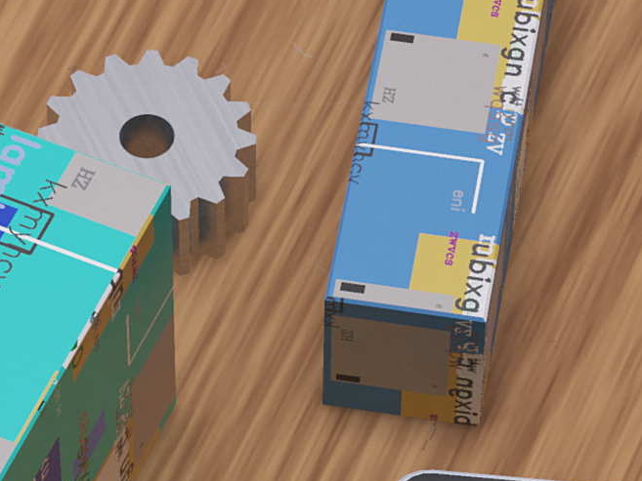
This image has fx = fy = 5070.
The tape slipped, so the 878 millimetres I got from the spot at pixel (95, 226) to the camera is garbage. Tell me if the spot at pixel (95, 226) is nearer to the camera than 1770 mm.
yes
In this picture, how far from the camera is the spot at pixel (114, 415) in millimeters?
1200 mm
